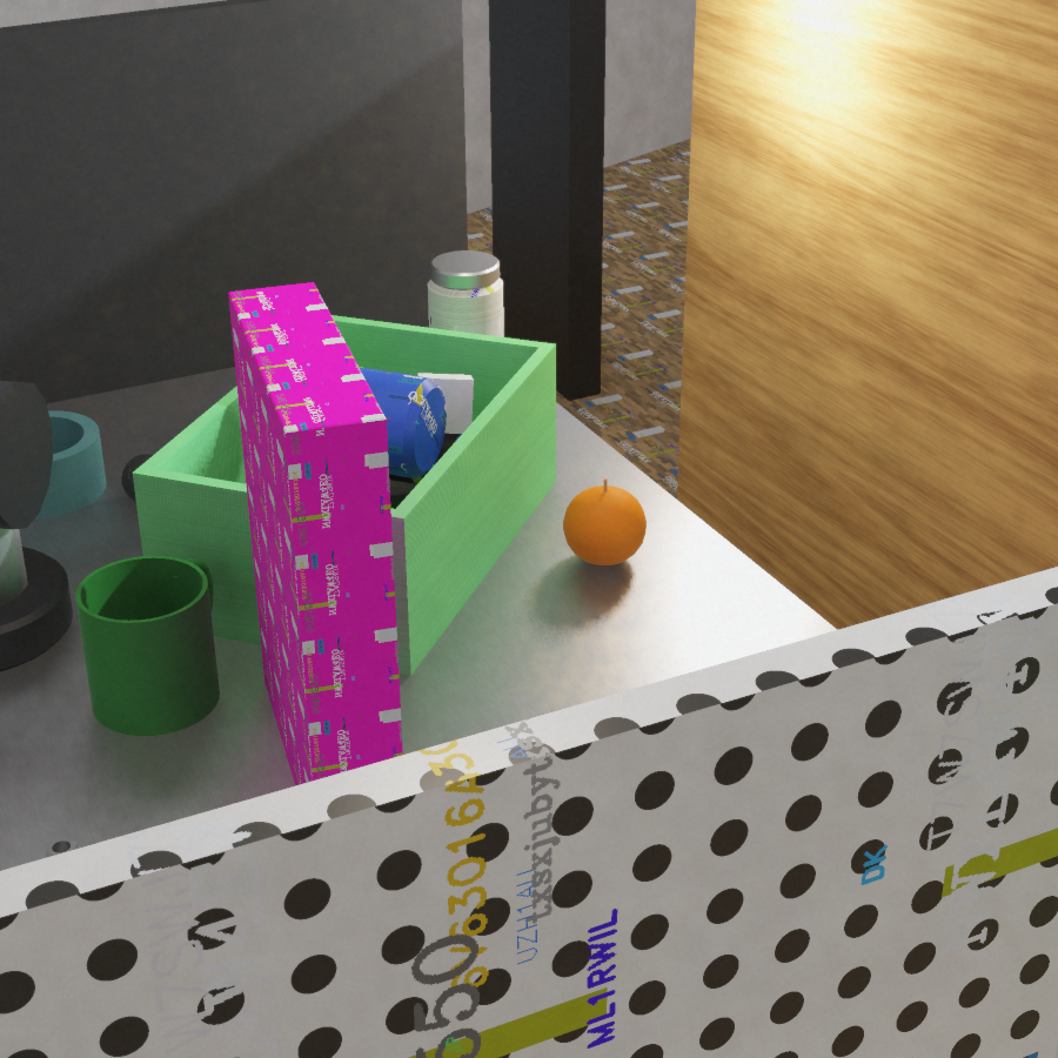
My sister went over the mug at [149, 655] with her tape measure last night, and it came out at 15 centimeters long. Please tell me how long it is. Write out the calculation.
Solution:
True size ≈ 15.0 cm (your figure)
There's nothing to calculate: the length is 15.0 cm.
